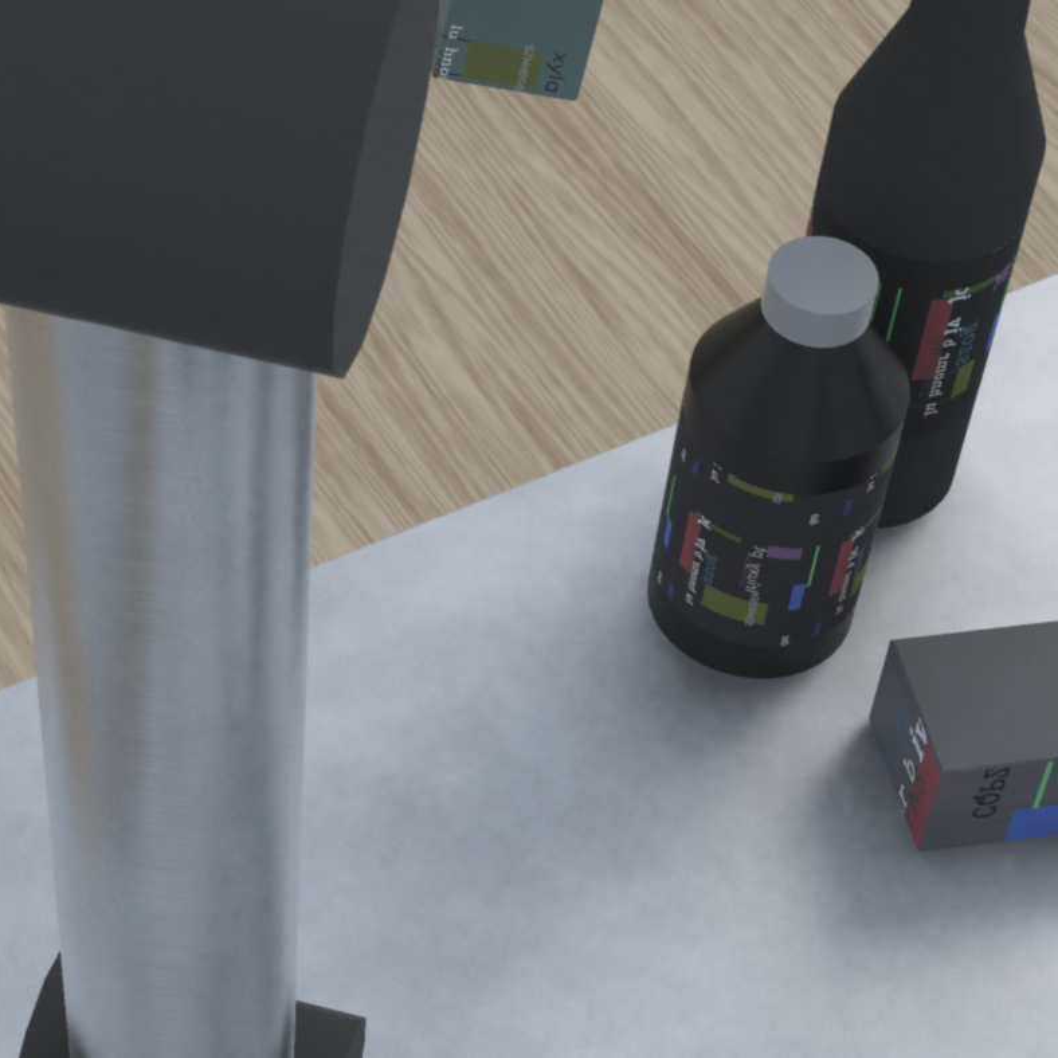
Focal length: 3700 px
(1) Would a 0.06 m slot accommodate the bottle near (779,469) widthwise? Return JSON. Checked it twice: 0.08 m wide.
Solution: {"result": false}
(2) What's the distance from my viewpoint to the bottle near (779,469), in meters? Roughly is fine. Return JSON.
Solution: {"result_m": 1.35}
